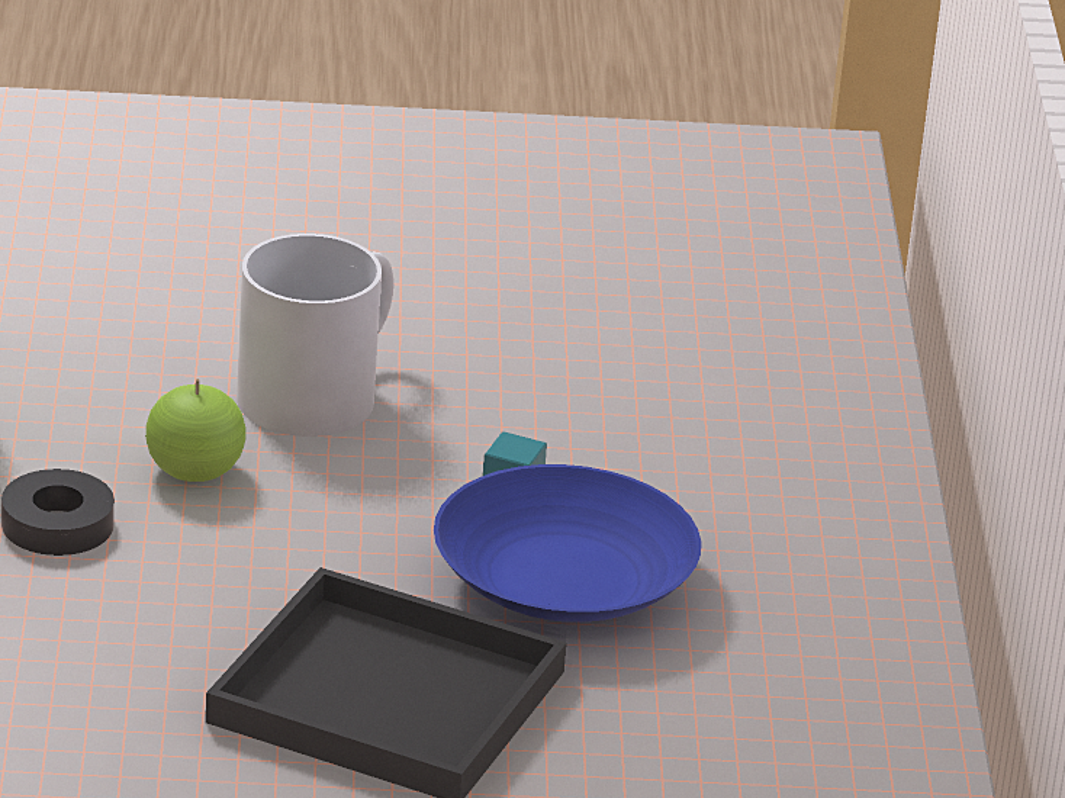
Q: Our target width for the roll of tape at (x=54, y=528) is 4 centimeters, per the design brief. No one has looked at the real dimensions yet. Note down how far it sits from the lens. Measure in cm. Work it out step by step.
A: Actual span ~ 6.9 cm
Edge pixels: (2, 512), (113, 512)
Apparent span = 113 - 2 = 111 px
Focal length ~ 4490 px
Depth = focal length * actual span / apparent span = 4490 * 6.9 / 111 = 279.1 cm
